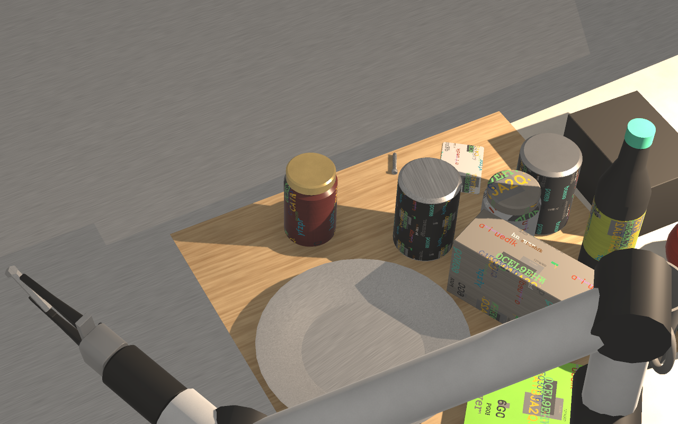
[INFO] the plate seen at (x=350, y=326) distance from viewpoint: 1.4 meters
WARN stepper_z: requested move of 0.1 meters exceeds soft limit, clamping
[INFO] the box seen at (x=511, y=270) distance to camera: 1.4 meters
